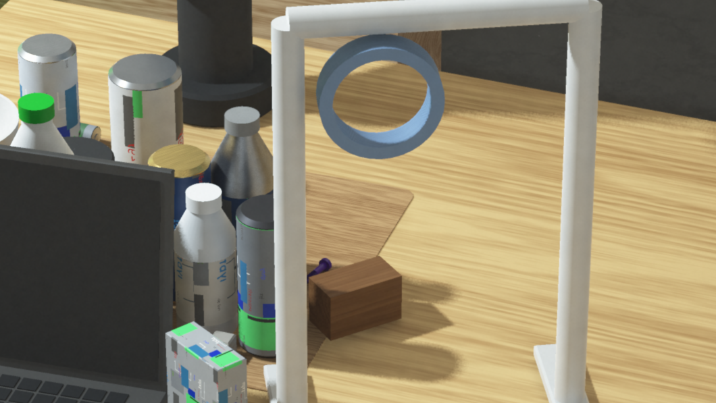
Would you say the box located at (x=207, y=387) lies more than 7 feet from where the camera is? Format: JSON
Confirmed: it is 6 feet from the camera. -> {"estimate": false}
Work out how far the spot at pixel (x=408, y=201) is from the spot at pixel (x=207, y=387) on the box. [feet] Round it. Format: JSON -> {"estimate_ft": 1}
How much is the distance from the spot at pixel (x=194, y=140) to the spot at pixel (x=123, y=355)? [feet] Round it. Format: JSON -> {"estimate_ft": 1}
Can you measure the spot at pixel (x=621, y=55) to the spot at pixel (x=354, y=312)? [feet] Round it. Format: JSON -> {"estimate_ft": 6}
